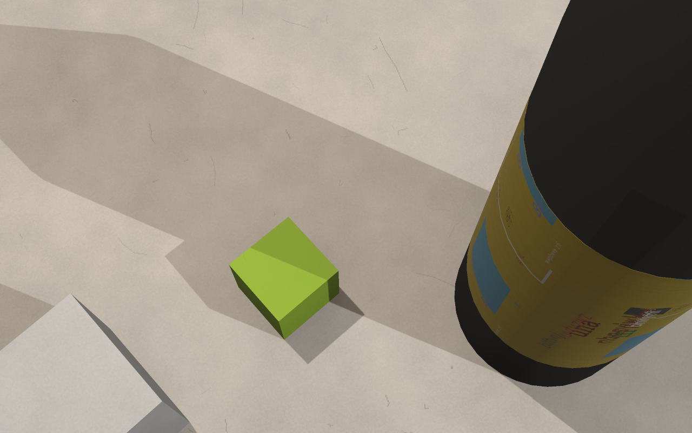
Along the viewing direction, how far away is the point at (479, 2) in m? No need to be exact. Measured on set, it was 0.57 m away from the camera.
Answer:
0.57 m
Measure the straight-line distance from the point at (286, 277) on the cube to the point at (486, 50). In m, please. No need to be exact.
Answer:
0.22 m
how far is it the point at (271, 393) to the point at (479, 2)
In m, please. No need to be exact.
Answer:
0.31 m
